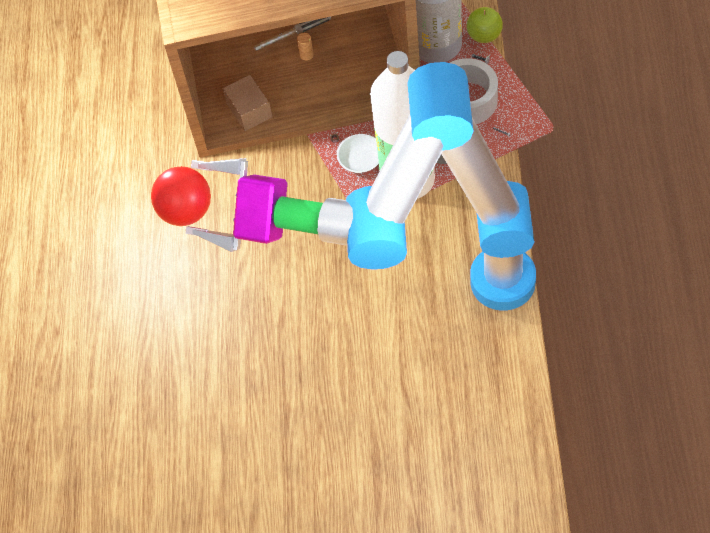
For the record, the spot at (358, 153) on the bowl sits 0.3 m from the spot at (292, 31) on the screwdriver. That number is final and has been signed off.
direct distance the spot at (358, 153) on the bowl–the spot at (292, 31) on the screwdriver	0.3 m
